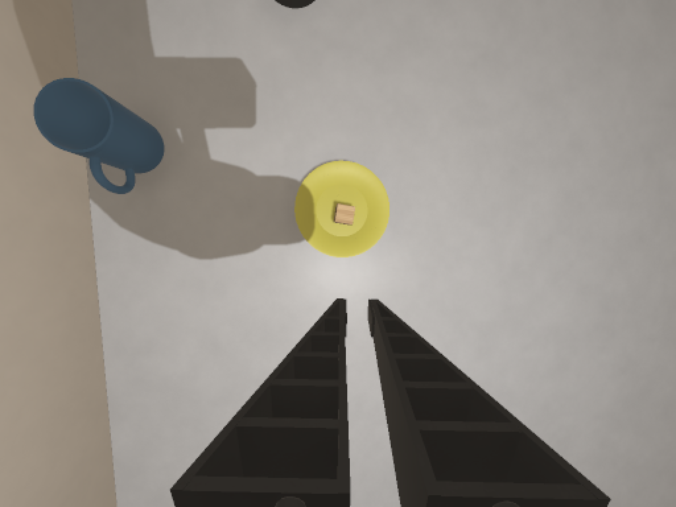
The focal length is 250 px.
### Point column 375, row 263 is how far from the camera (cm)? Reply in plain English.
41.2cm.

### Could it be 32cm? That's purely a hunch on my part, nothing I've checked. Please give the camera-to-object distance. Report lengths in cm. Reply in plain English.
It's about 41.2cm away.

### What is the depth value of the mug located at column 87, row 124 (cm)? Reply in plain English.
31.9cm, roughly.

